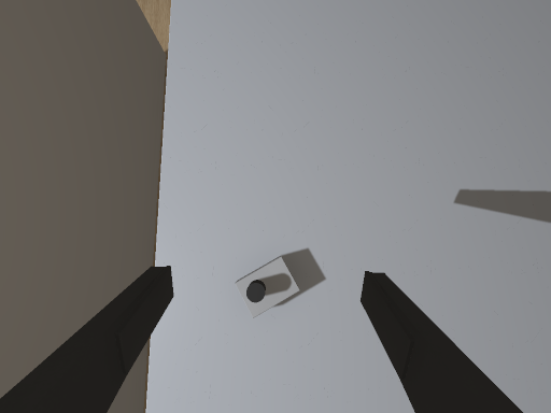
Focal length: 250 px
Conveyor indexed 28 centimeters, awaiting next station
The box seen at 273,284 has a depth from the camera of 35.2 centimeters.
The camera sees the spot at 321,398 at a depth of 36.6 centimeters.
